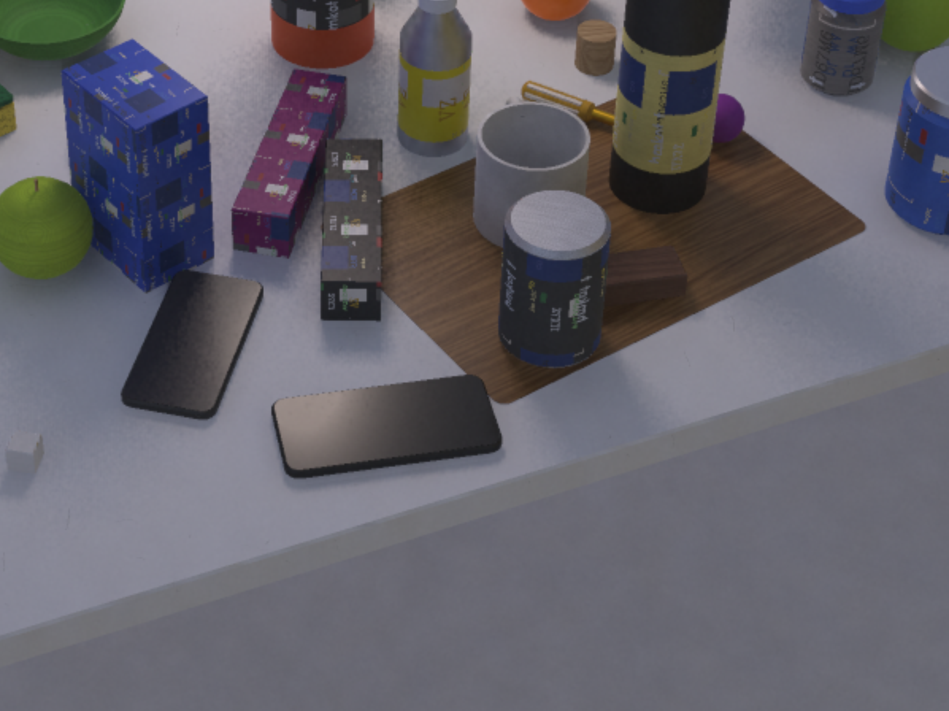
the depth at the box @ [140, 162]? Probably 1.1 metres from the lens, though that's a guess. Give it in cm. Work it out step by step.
True span: about 18.4 cm
Edge pixels: (130, 40), (152, 288)
Span in the image = sqrt((152 - 130)^2 + (288 - 40)^2) = 249 px
Focal length: about 2270 px
Distance = focal length * true span / span in the image = 2270 * 18.4 / 249 = 167.7 cm
